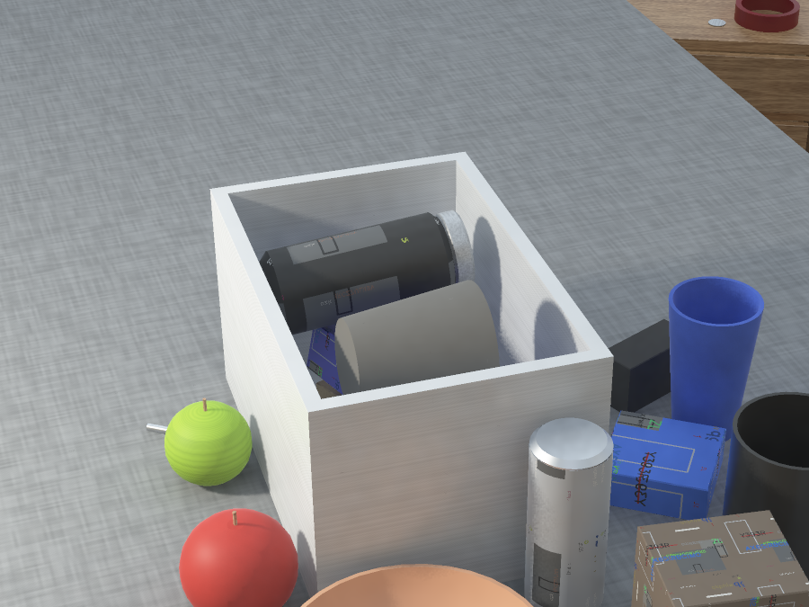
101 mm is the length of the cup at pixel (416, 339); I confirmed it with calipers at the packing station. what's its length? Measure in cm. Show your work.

True size ≈ 10.1 cm (as stated)
So the length is 10.1 cm.
